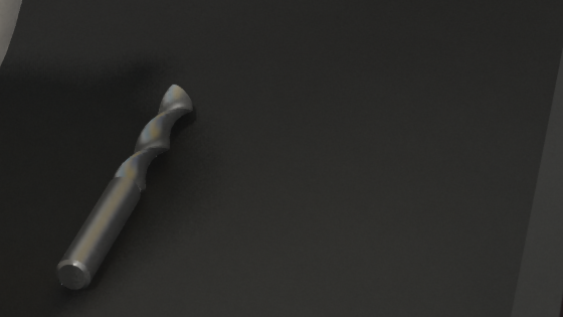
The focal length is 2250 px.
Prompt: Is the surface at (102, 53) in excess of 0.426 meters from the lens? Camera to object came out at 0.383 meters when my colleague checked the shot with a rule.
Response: no

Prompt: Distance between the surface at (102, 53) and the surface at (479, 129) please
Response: 0.066 meters

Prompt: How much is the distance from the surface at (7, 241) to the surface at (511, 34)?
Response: 0.11 meters

